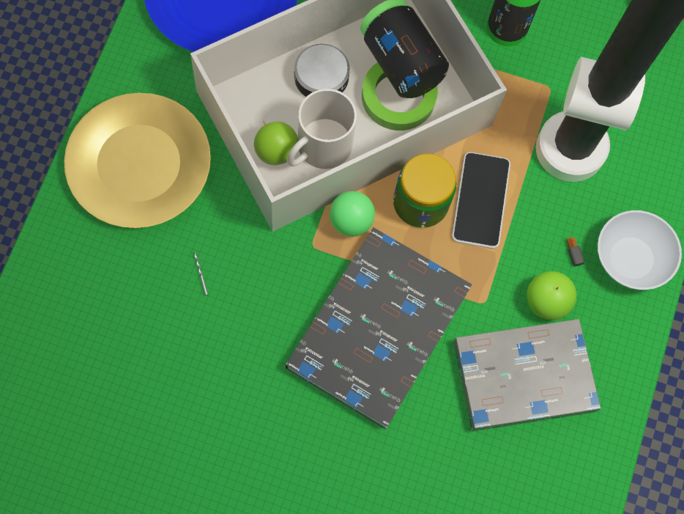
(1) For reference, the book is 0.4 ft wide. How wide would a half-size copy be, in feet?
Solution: 0.2 ft
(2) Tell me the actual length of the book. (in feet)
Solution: around 0.6 ft
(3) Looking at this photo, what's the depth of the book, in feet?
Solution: around 3.9 ft
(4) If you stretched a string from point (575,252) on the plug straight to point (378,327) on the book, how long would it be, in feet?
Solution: around 0.8 ft
